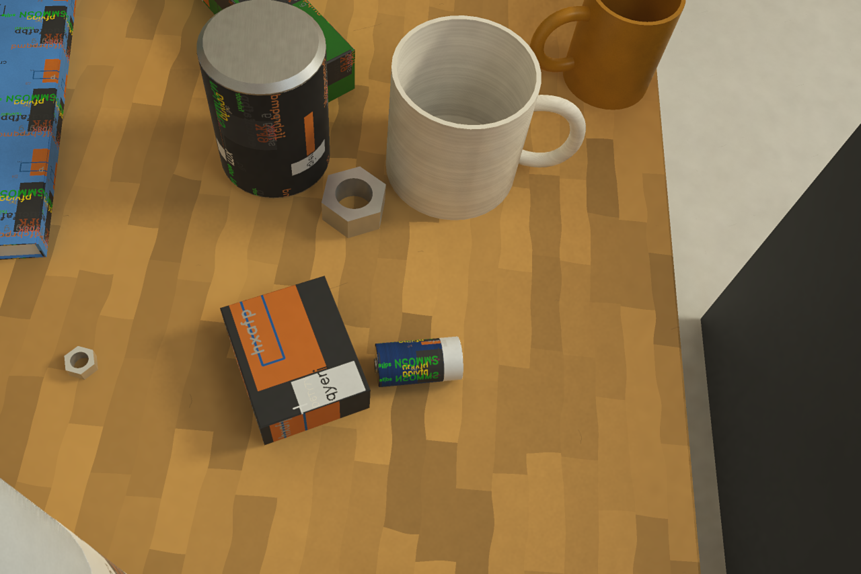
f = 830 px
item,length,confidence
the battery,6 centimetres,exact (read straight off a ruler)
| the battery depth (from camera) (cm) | 56 |
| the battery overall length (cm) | 6 |
